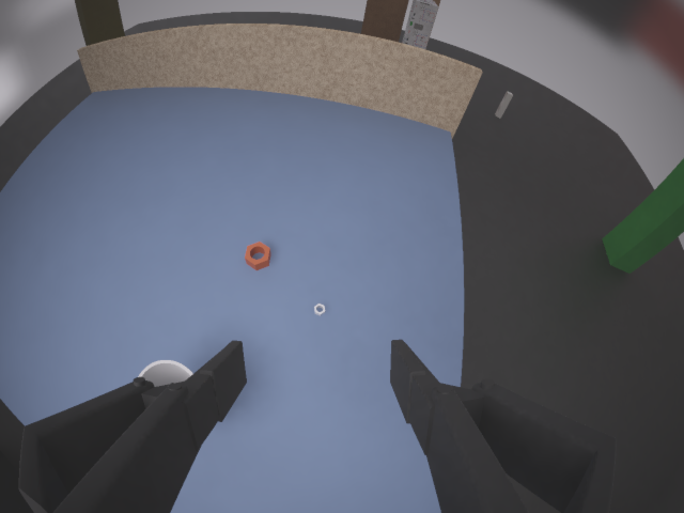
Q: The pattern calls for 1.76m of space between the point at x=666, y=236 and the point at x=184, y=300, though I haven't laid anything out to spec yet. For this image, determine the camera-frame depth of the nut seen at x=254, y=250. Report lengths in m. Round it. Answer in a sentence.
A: It's about 0.39m away.
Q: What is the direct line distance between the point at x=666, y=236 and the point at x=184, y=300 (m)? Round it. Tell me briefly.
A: Estimated: 2.34m.
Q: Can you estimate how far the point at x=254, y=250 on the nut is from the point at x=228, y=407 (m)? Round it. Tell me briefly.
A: About 0.3m.
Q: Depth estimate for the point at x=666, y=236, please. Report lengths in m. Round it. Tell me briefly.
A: 0.97m.
